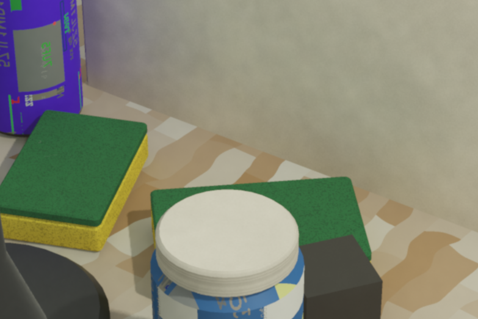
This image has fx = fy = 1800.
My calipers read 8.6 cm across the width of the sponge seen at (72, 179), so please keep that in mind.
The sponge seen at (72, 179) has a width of 8.6 cm.
